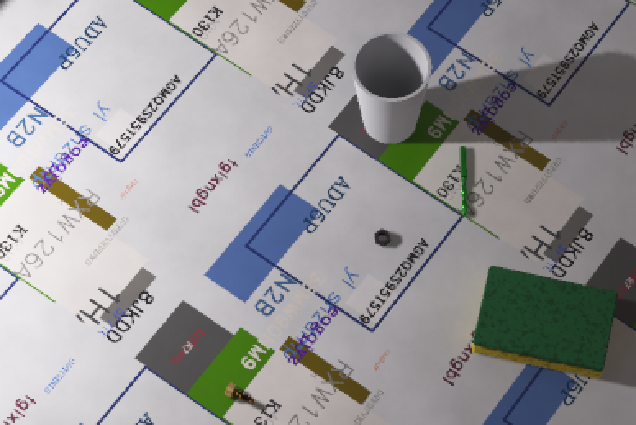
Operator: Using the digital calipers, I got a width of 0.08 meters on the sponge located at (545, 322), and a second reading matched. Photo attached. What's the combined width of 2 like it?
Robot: 0.16 meters
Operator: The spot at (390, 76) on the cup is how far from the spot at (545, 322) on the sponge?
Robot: Approximately 0.27 meters
